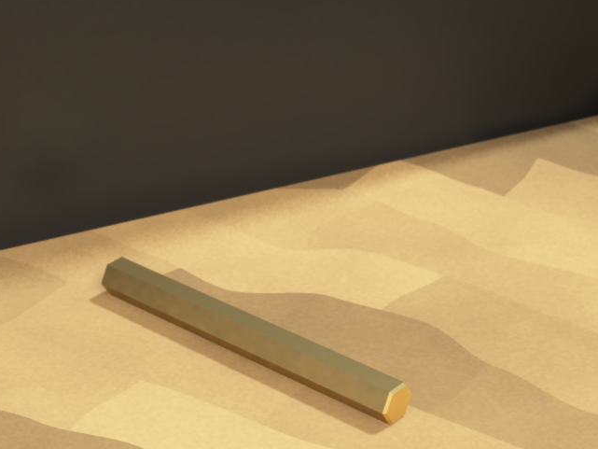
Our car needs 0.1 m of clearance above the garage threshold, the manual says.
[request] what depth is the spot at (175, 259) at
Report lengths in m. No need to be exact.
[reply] Approx. 0.29 m.
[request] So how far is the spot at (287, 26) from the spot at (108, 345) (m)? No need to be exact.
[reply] Approx. 0.07 m.
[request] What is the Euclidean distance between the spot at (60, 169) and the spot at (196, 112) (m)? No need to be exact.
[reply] Approx. 0.03 m.
